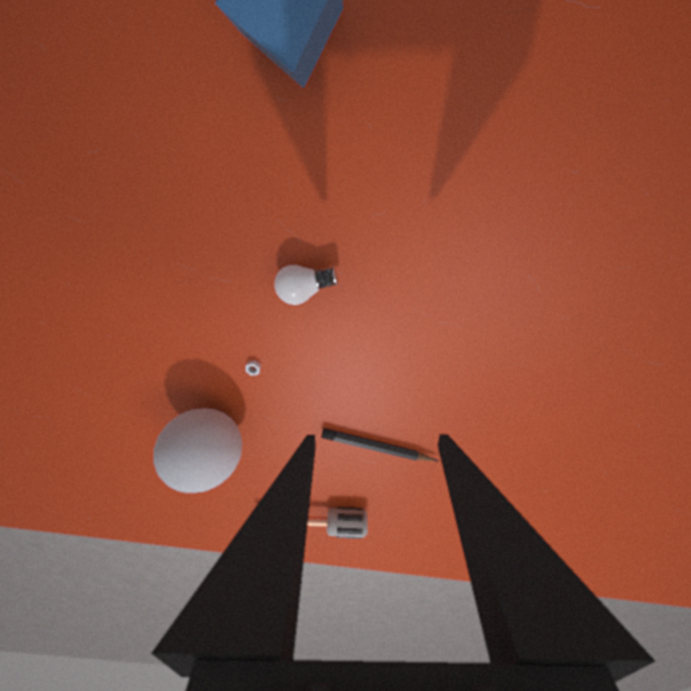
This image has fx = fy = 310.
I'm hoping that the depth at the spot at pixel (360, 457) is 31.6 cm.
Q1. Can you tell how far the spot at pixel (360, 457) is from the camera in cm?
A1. That's 28.4 cm.

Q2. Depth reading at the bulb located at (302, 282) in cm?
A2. It's about 17.9 cm away.

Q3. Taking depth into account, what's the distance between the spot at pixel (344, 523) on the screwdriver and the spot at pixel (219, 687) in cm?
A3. Around 26.1 cm, point to point.

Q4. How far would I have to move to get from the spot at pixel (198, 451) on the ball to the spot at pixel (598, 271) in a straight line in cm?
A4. ~28.5 cm

